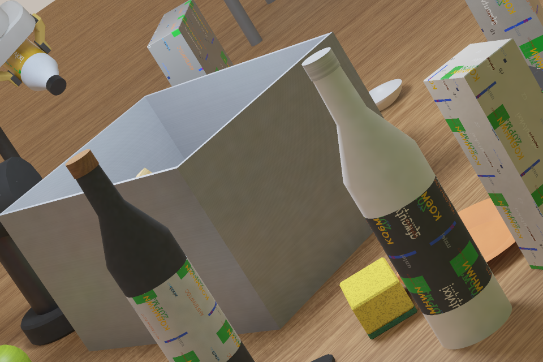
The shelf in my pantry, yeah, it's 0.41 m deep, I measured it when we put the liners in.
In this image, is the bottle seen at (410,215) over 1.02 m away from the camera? Yes
